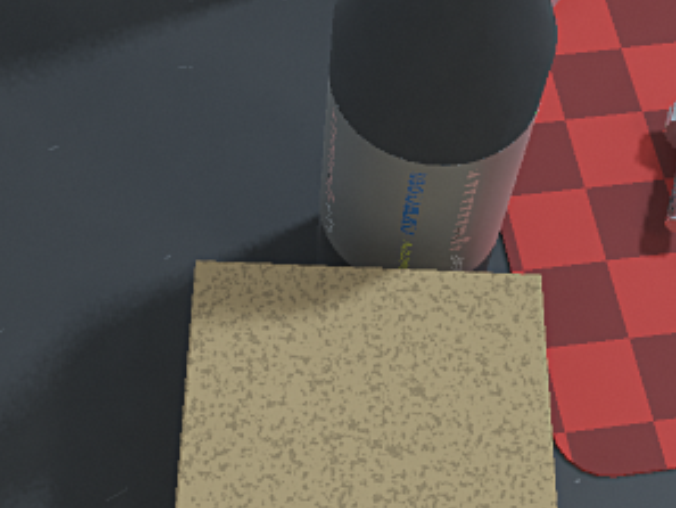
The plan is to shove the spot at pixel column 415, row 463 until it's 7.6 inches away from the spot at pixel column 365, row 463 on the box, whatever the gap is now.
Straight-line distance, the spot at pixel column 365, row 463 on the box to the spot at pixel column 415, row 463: 0.5 inches.
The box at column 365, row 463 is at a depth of 14.3 inches.
